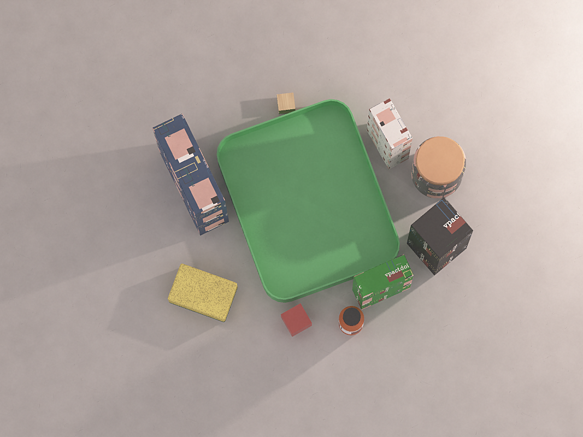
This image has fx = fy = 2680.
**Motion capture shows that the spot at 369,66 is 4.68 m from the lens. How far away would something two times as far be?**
Going by the figure you gave, it's 9.36 m.

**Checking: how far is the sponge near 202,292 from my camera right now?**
The camera is 4.58 m from the sponge near 202,292.

